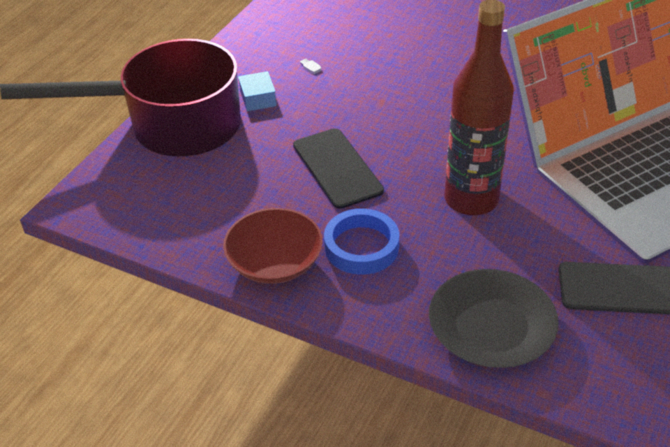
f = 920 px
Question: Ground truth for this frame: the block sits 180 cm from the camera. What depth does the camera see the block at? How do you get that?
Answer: Distance ≈ 180.0 cm (your figure)
No estimate is needed, so the answer is 180.0 cm.
